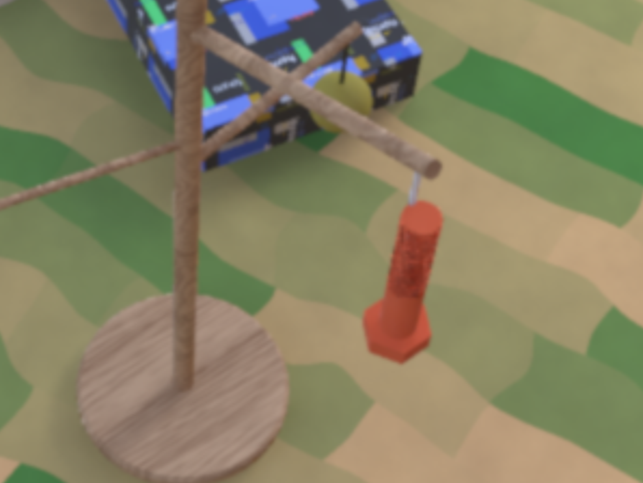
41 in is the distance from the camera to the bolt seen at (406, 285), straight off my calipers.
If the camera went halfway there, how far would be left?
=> That comes to 20.5 in.
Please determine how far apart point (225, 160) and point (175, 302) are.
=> It comes to 12.8 in.
